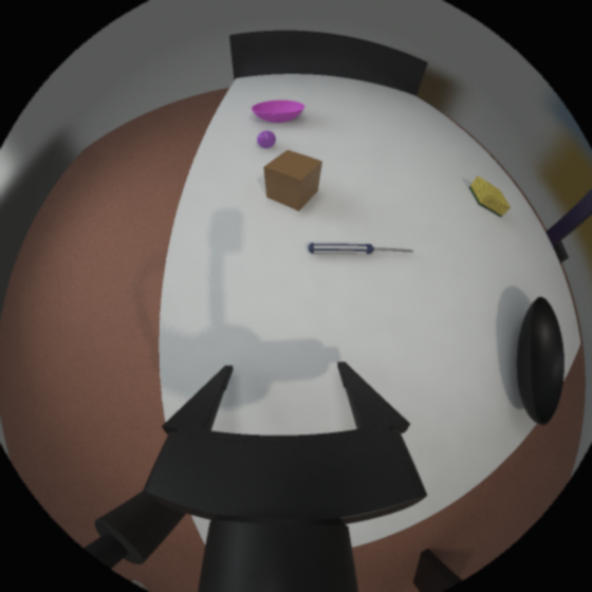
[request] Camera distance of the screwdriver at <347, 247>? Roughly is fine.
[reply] Approx. 20 cm
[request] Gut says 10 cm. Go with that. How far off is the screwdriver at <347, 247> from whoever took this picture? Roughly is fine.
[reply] Approx. 20 cm
